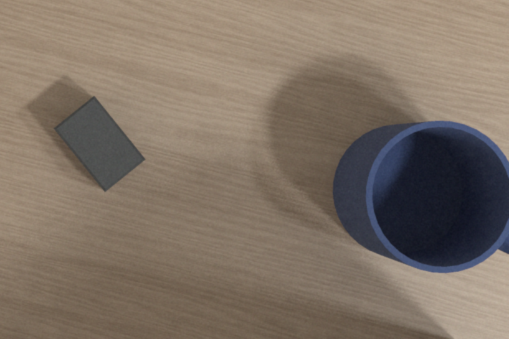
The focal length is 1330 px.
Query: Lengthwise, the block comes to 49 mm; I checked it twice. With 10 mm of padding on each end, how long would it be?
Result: 69 mm
